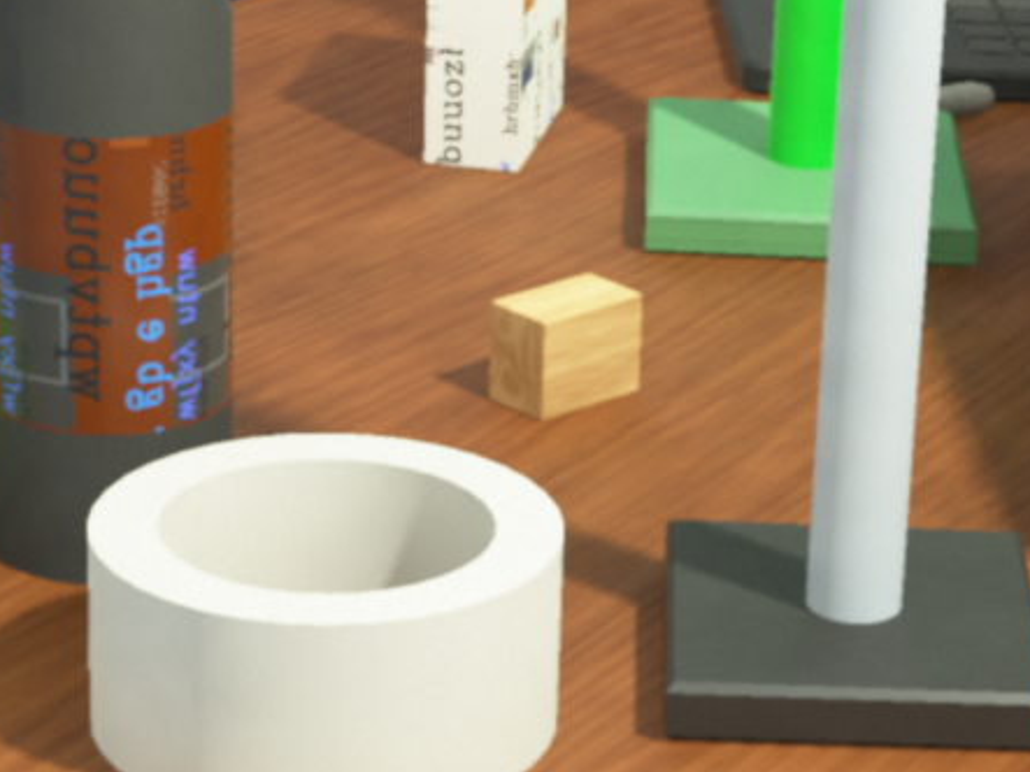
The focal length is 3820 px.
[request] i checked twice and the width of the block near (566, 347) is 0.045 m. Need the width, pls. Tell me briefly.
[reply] 0.045 m
